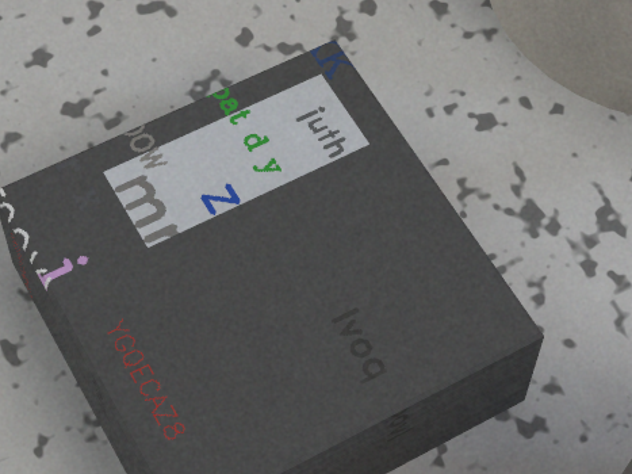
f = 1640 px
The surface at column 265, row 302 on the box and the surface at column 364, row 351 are 20 millimeters apart.
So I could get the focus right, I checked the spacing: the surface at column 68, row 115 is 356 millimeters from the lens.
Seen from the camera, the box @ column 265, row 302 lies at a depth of 300 millimeters.
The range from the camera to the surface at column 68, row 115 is 356 millimeters.
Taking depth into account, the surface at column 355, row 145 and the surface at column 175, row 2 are 76 millimeters apart.
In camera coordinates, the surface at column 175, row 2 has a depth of 372 millimeters.
